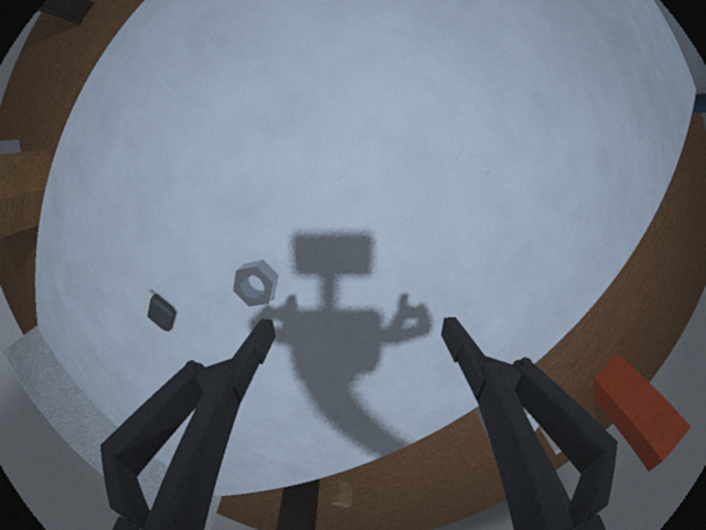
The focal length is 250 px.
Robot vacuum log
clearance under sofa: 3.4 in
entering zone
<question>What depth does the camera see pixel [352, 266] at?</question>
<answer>7.8 in</answer>
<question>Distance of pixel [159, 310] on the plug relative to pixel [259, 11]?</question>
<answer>11.7 in</answer>
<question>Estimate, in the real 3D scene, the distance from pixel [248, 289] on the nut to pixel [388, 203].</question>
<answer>5.2 in</answer>
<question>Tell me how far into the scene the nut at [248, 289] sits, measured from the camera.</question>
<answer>7.8 in</answer>
